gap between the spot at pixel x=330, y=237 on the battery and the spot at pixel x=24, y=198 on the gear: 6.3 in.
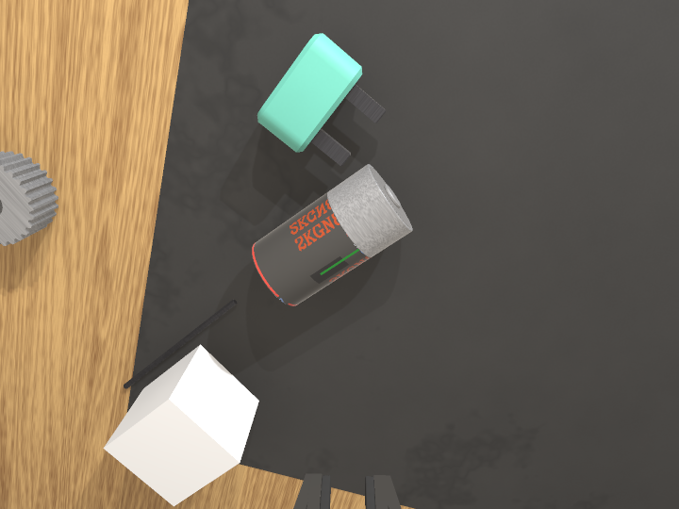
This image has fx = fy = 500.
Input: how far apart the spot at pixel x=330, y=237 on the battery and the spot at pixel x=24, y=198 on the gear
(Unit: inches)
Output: 6.3 in
